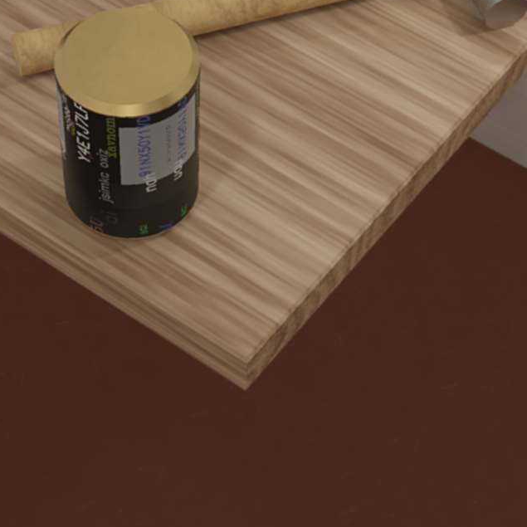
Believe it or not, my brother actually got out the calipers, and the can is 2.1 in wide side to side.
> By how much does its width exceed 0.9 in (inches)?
Going by the figure you gave, it's 1.2 in.
